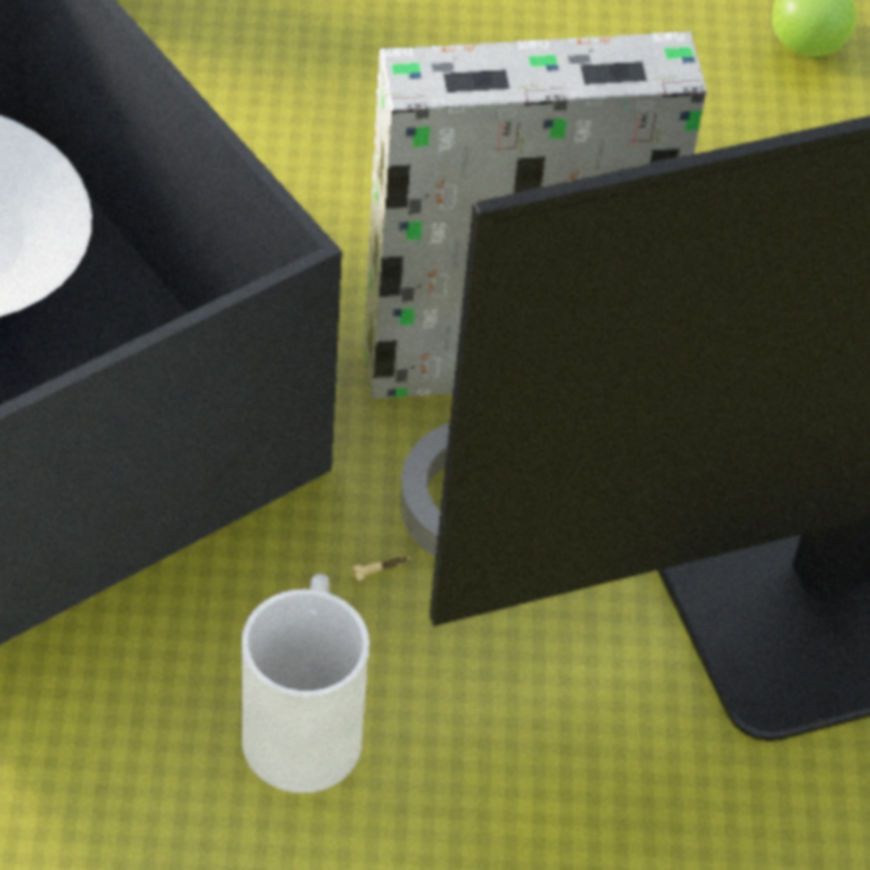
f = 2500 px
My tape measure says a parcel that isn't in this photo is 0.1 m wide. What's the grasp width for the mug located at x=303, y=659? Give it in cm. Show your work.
Distance from the camera ≈ 146.0 cm
Opposite edges: (243, 683), (364, 683)
Size in pixels = 364 − 243 = 121 px
Physical size = distance from the camera × size in pixels / focal length = 146.0 × 121 / 2500 = 7.1 cm
